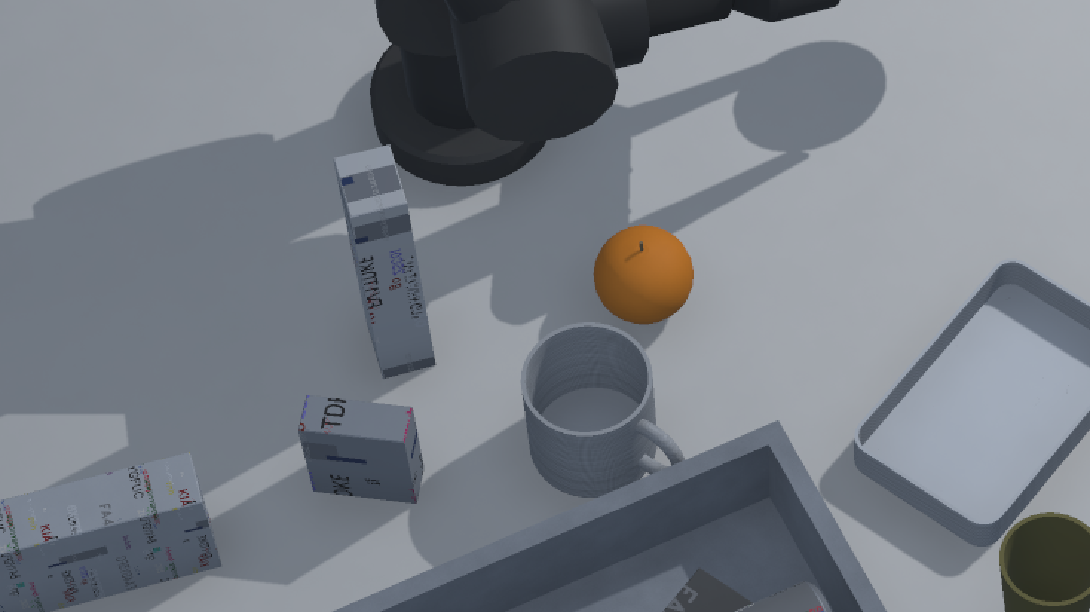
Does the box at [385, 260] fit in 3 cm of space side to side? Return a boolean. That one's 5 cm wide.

false

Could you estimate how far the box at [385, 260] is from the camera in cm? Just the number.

287

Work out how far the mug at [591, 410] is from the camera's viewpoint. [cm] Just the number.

300

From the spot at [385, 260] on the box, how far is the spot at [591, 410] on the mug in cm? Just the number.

24

